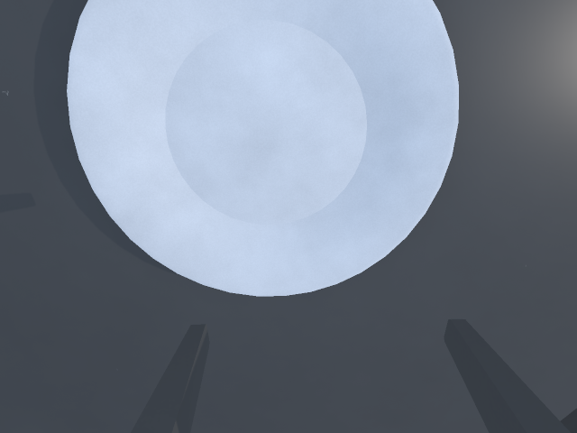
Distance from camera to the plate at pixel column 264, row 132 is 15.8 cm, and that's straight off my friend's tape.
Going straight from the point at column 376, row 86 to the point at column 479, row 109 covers 5 cm.
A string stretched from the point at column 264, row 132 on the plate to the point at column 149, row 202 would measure 6.4 cm.
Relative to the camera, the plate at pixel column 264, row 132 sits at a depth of 15.8 cm.
